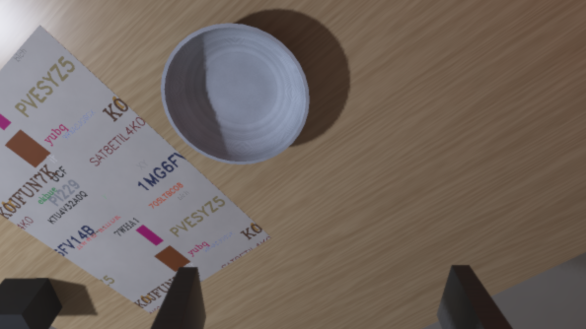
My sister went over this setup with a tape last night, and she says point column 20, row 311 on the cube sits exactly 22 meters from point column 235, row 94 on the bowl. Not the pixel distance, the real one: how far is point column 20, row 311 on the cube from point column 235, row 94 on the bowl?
That 22 meters doesn't fit this picture. I'd estimate 0.35 meters.
